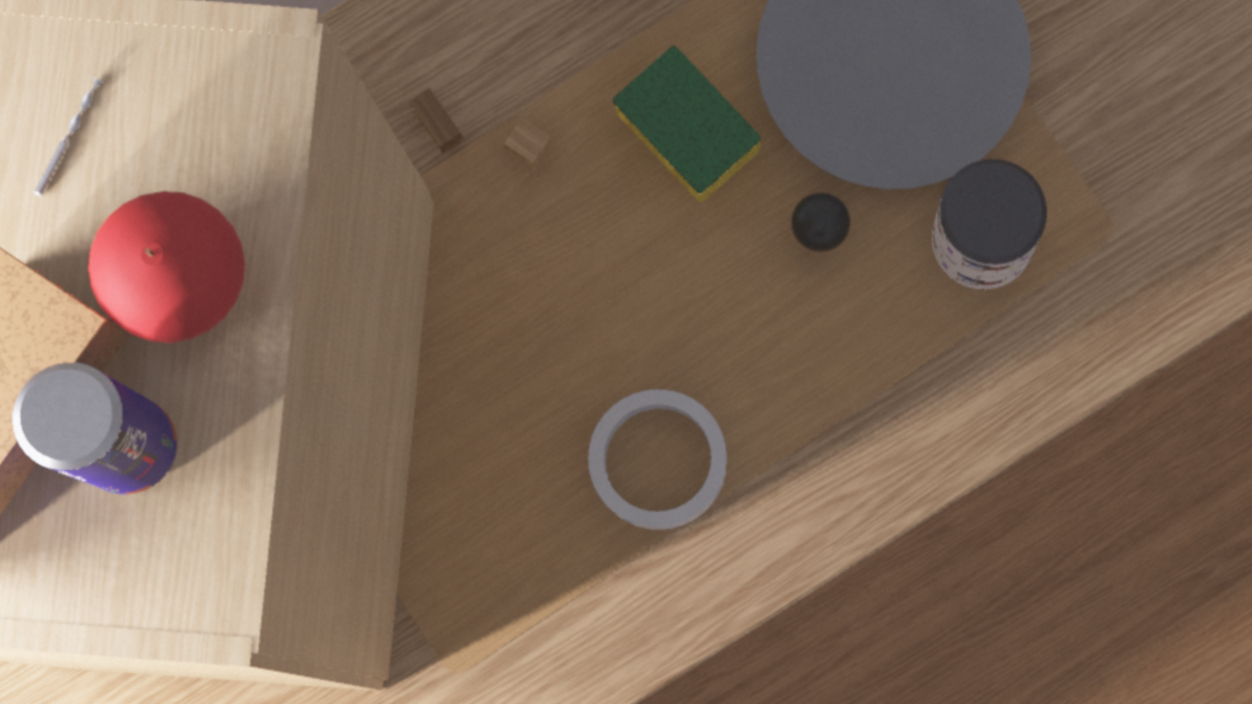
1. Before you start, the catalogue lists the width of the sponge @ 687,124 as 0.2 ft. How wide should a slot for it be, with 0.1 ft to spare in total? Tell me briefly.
That comes to 0.3 ft.
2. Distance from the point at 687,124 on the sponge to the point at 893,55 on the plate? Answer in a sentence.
In the real scene, the point at 893,55 on the plate and the point at 687,124 on the sponge are separated by 0.5 ft, point to point.
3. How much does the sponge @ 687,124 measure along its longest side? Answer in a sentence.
The true length of the sponge @ 687,124, not its pixel size, is 0.3 ft.
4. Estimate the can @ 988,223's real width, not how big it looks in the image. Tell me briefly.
The width of the can @ 988,223 is 0.2 ft.
